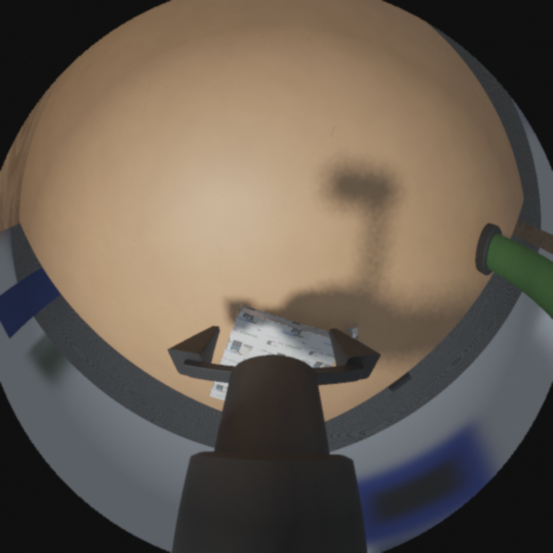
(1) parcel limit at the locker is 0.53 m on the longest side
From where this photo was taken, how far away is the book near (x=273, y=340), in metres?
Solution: 0.198
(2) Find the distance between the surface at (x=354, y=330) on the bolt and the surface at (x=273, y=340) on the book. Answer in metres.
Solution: 0.095
